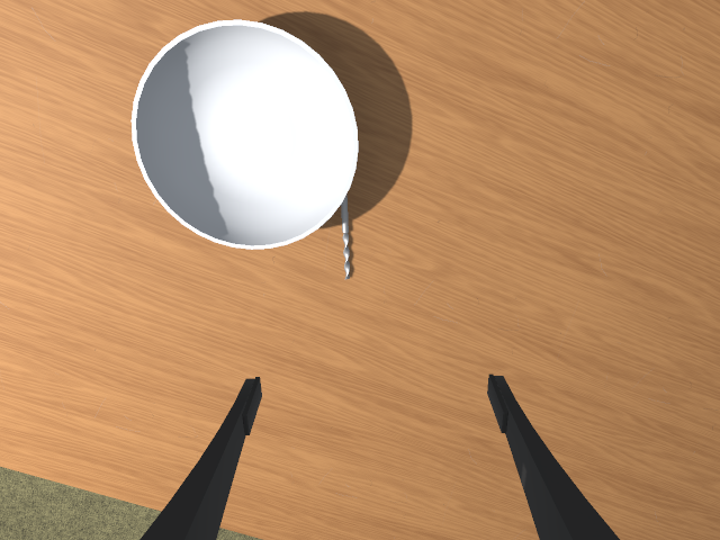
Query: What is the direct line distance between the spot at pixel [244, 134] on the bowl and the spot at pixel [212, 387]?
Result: Roughly 232mm in a straight line.
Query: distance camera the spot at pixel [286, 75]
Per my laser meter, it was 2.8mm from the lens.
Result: Roughly 343mm. The 2.8mm figure must have the wrong number or unit.
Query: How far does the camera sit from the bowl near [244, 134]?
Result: It's roughly 363mm from the lens.
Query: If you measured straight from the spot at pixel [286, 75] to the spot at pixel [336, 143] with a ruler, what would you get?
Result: 56mm or so.
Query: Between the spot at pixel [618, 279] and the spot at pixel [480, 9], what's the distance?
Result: approx 241mm
